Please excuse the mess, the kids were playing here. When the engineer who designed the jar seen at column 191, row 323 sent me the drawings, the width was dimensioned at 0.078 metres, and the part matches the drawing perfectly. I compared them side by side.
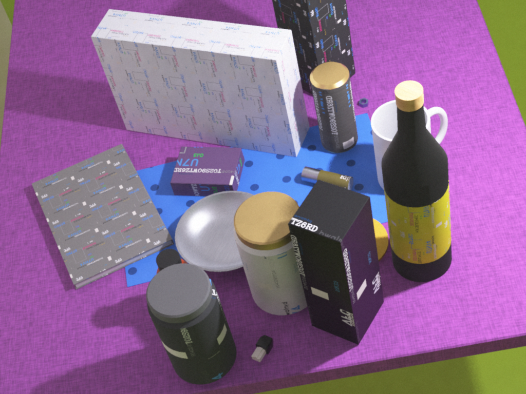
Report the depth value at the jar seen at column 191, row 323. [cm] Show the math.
True size ≈ 7.8 cm, as given
Endpoints: (158, 335), (223, 312)
Size in pixels = sqrt((223 - 158)^2 + (335 - 312)^2) = 69 px
Focal length ≈ 1010 px
Distance = focal length * true size / size in pixels = 1010 * 7.8 / 69 = 114.2 cm
